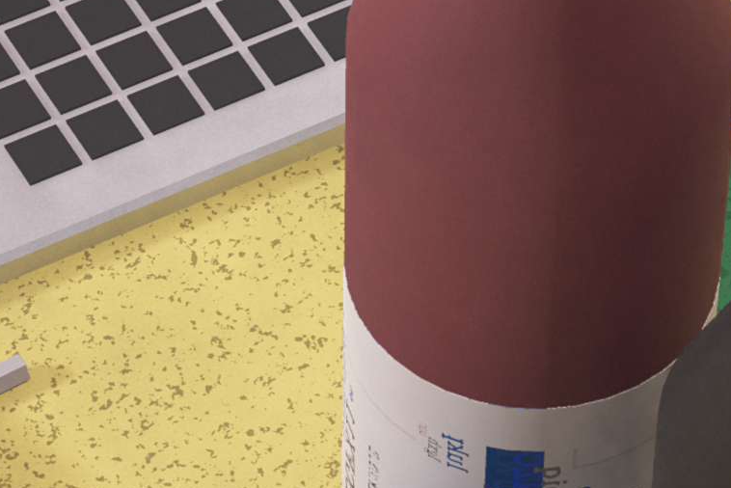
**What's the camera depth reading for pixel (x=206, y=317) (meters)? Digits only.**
1.36

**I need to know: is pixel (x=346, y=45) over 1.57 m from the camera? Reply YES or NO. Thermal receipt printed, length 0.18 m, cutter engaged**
NO

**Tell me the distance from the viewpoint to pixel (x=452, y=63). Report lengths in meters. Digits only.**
1.08

